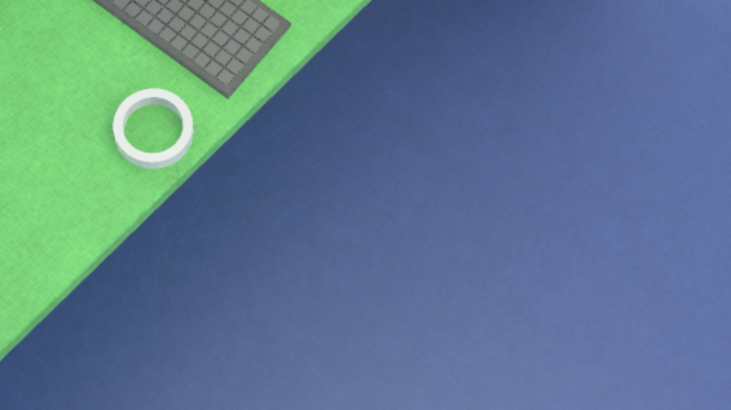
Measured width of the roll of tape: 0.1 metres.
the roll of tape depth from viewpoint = 2.8 metres.
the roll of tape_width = 0.1 metres.
